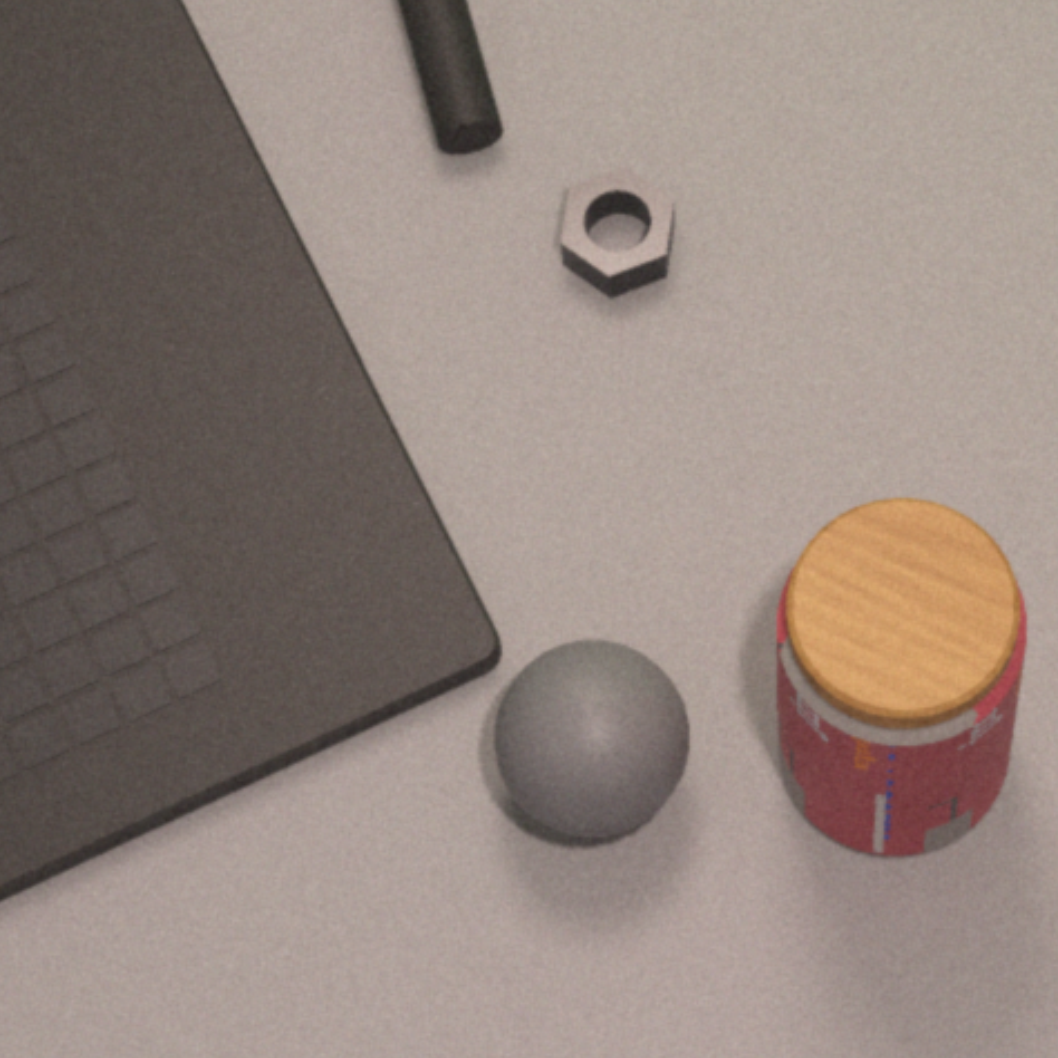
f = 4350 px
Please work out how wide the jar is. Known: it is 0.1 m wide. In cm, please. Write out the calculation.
True size = 10.0 cm (given)
There's nothing to calculate: the width is 10.0 cm.
